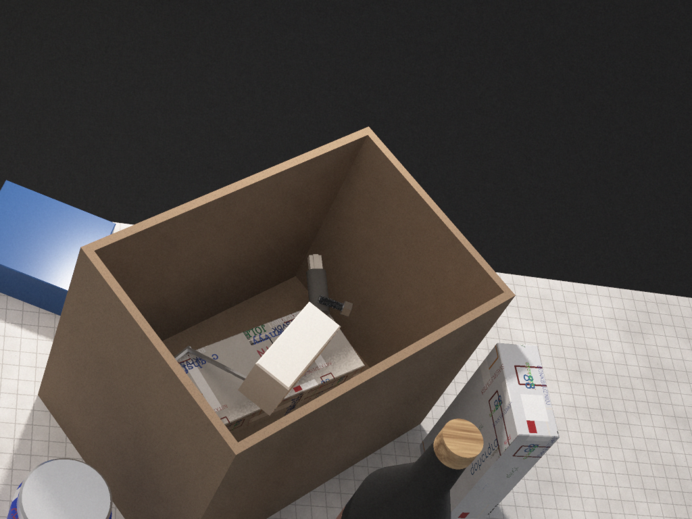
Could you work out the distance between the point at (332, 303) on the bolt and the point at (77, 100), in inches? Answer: 46.4 in
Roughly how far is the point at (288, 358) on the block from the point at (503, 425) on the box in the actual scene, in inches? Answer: 7.4 in
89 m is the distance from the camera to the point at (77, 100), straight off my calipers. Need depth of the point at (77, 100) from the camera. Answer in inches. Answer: It looks closer to 89.3 in, so I'd double-check that 89 m.
